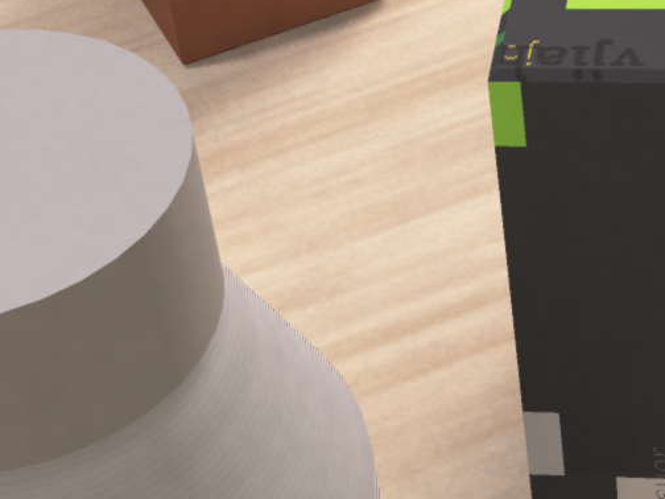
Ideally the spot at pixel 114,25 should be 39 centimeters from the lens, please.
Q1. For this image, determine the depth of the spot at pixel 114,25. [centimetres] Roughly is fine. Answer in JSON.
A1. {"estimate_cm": 34}

